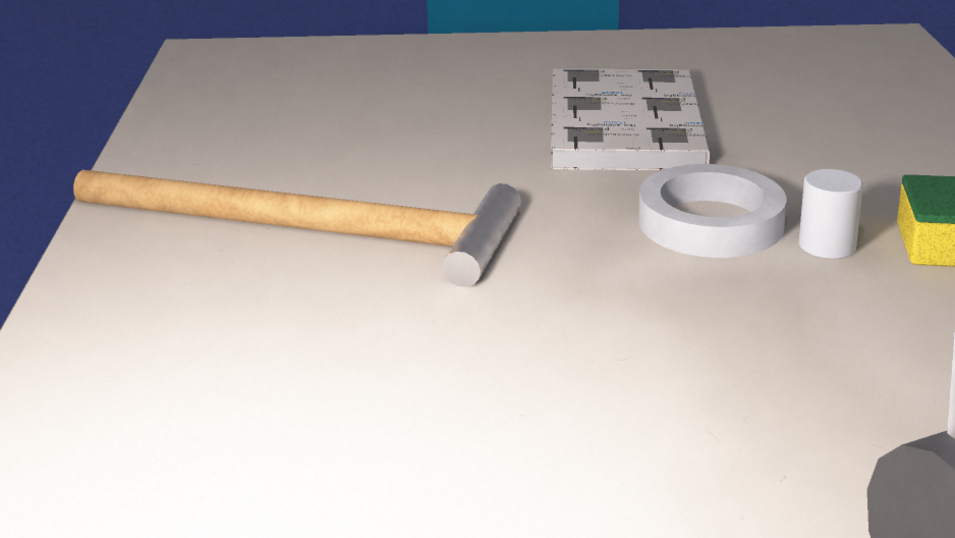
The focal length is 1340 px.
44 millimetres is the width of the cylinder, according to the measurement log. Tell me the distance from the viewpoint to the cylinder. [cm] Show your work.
True size = 4.4 cm, as given
Edges: (801, 211), (859, 216)
Apparent size = sqrt((859 - 801)^2 + (216 - 211)^2) = 58 px
Distance = focal length * true size / apparent size = 1340 * 4.4 / 58 = 101.7 cm
